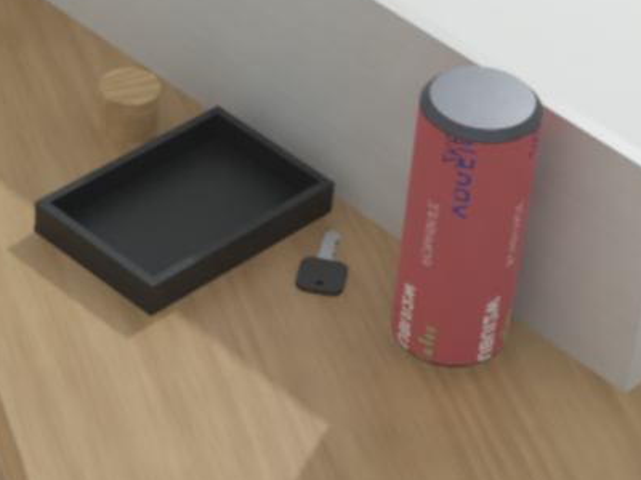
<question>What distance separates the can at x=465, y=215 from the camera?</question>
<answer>~115.1 centimeters</answer>
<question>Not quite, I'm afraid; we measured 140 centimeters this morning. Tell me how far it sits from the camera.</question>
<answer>140 centimeters</answer>
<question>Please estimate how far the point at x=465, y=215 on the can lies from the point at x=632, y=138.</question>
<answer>~27.4 centimeters</answer>
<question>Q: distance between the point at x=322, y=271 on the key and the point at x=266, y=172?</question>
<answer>~9.4 centimeters</answer>
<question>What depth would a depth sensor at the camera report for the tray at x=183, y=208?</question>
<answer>~155.5 centimeters</answer>
